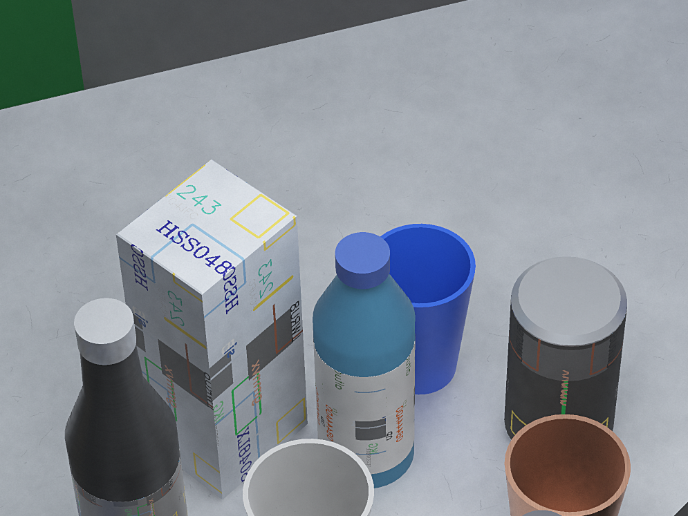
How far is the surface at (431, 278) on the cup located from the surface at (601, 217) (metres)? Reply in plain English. Taking depth into account, the surface at (431, 278) on the cup and the surface at (601, 217) are 0.16 meters apart.
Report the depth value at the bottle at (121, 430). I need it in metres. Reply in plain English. The distance from the camera to the bottle at (121, 430) is 1.21 meters.
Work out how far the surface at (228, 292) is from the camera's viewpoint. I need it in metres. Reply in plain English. Measured from the camera, the surface at (228, 292) is 1.26 meters away.
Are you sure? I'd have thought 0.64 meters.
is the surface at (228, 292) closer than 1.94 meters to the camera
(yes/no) yes
